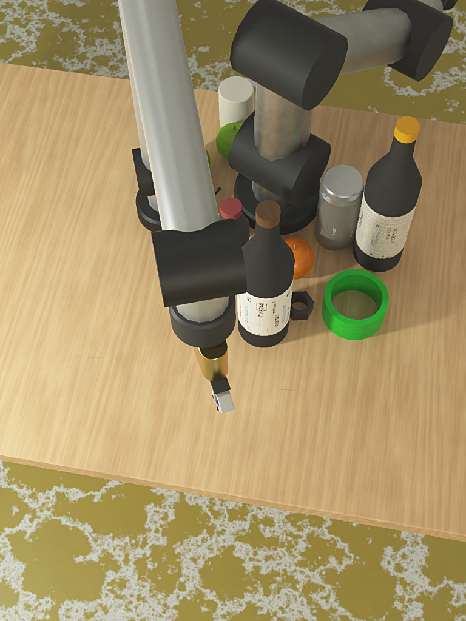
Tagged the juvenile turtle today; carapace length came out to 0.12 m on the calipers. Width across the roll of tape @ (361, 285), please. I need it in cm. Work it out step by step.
Depth ≈ 132.1 cm
Edge pixels: (323, 299), (386, 309)
Size in pixels = √((386 - 323)² + (309 - 299)²) = 64 px
Focal length ≈ 910 px
Real size = depth × size in pixels / focal length = 132.1 × 64 / 910 = 9.3 cm
